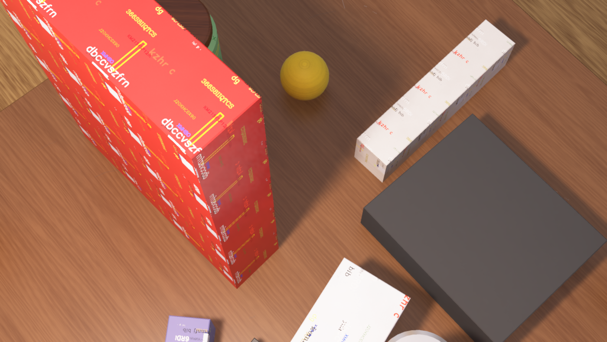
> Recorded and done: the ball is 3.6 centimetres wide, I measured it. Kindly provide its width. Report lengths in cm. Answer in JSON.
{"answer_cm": 3.6}
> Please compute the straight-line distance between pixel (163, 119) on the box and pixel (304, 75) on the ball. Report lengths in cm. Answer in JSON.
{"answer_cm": 25.4}
